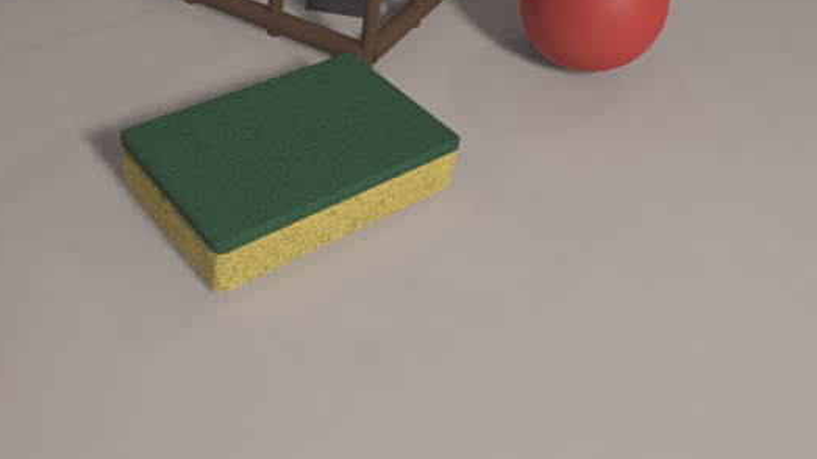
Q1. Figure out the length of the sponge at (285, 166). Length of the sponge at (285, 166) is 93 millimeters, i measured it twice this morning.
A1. 93 millimeters

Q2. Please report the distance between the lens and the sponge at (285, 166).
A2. 256 millimeters

